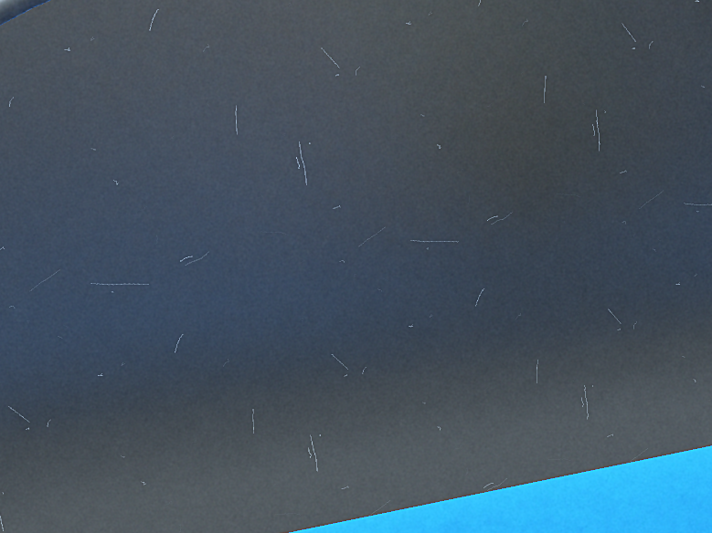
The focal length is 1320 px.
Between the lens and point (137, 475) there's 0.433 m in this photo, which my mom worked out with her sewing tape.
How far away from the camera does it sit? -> 0.433 m.
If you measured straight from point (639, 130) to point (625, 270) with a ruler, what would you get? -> 0.052 m.
